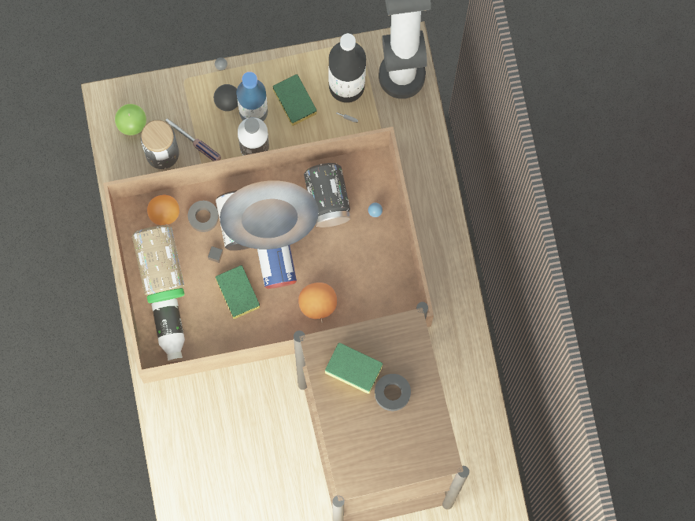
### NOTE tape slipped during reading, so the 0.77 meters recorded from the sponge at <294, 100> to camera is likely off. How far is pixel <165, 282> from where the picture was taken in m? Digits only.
4.4

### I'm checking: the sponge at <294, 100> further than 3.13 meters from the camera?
yes

